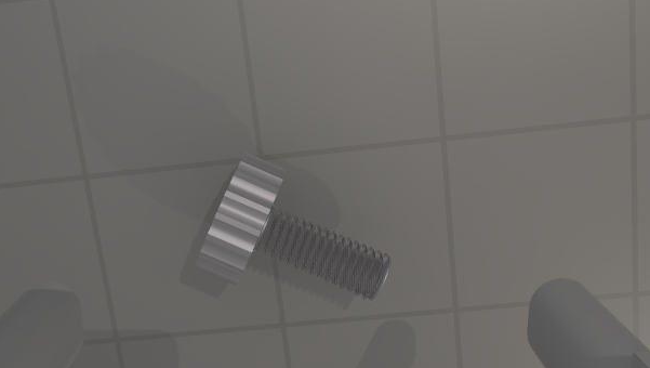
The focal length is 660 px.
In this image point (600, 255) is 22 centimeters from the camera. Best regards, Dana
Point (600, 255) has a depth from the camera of 22 centimeters.
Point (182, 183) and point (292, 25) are 6 centimeters apart.
